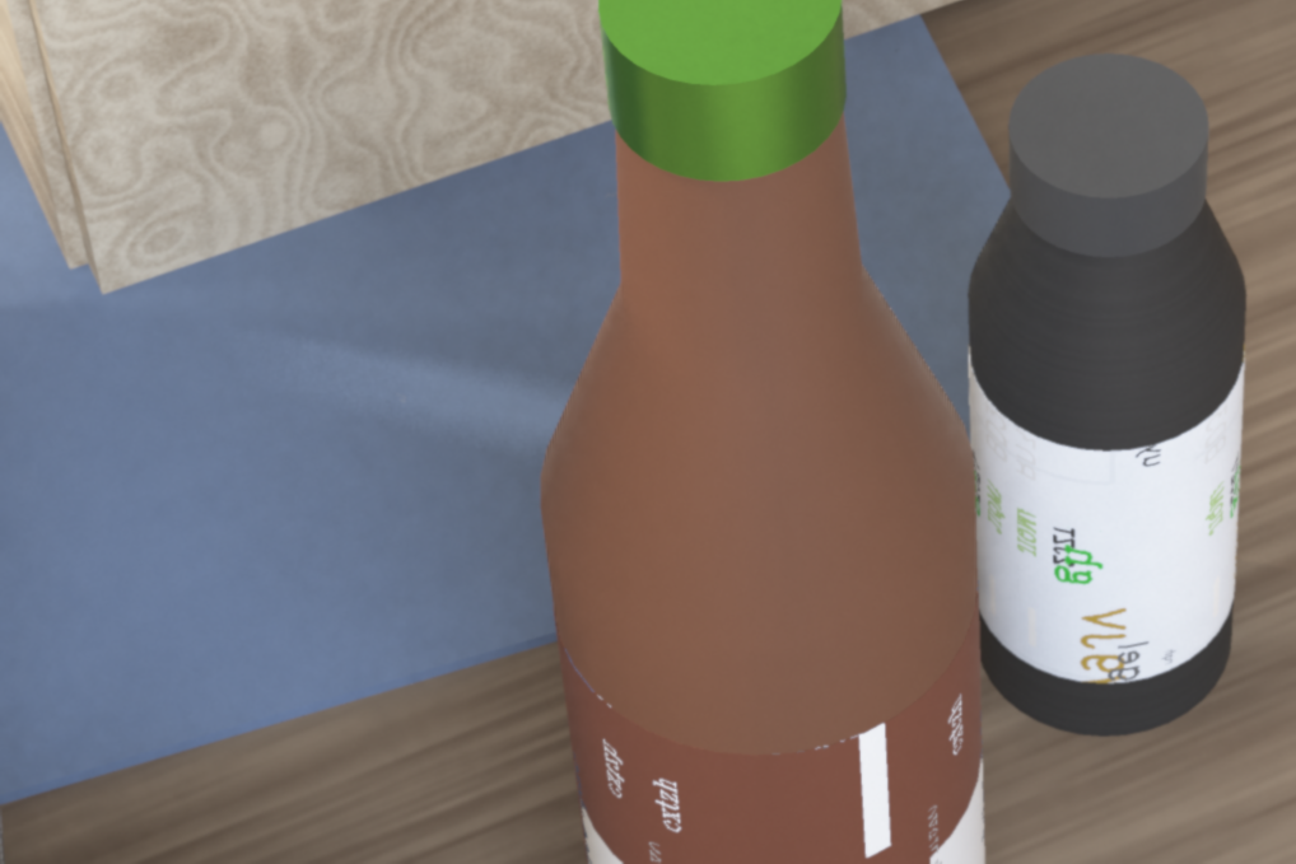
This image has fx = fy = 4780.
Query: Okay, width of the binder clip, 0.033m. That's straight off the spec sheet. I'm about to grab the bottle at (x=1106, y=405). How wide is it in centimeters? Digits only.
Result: 4.2
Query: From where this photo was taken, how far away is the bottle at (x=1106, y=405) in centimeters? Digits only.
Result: 73.3
